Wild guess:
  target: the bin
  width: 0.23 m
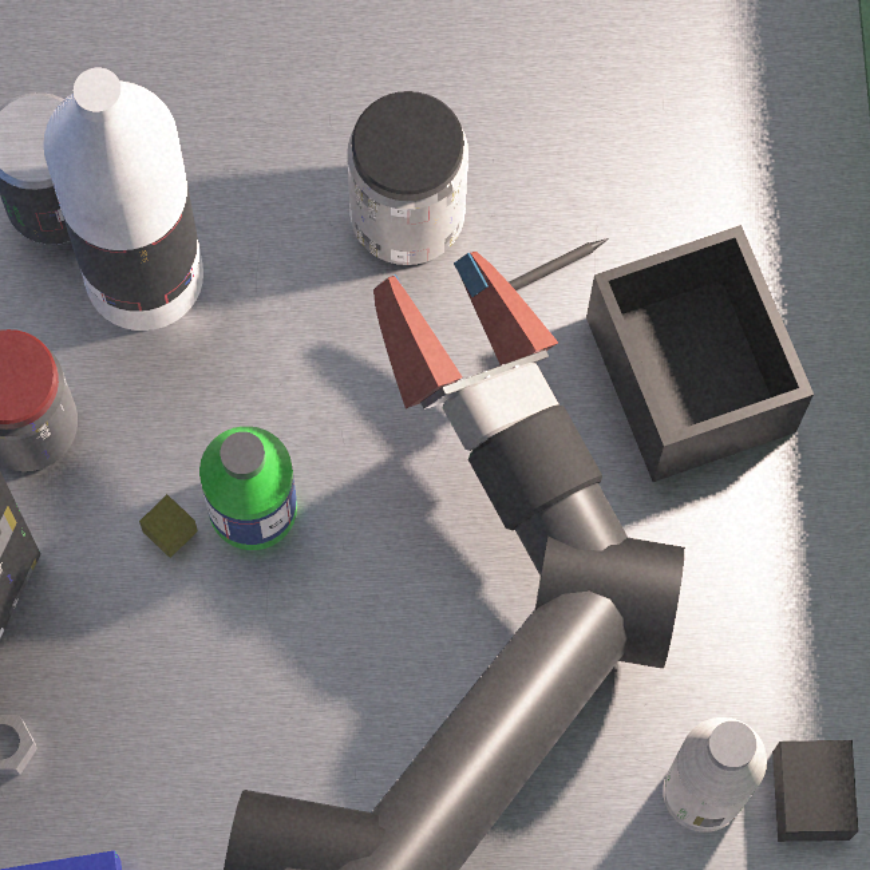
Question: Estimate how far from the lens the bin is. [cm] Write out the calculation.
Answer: Physical size ≈ 12.6 cm
Endpoints: (613, 386), (781, 318)
Size in pixels = √((781 − 613)² + (386 − 318)²) = 181 px
Focal length ≈ 2630 px
Distance from the camera = focal length × physical size / size in pixels = 2630 × 12.6 / 181 = 183.1 cm
